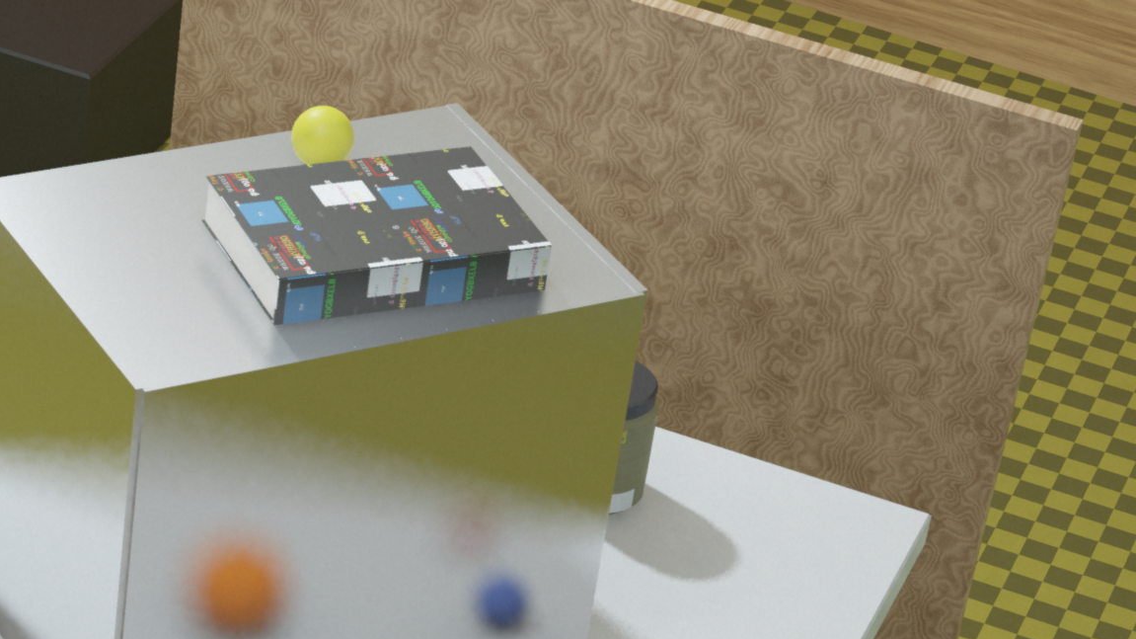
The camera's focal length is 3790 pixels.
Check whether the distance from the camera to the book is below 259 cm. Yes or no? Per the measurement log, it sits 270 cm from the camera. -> no
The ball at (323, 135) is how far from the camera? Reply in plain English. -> Along the camera's viewing axis, the ball at (323, 135) is 281 cm out.
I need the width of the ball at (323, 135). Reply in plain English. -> The width of the ball at (323, 135) is 5 cm.
